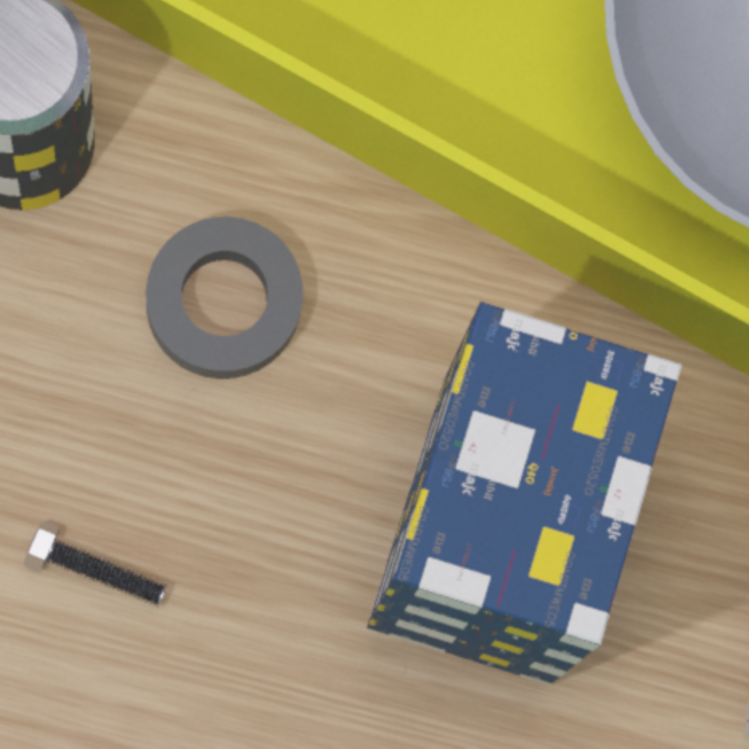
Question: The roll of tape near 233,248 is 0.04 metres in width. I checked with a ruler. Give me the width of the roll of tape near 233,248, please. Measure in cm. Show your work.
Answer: Actual span = 4.0 cm (as stated)
No estimate is needed, so the answer is 4.0 cm.
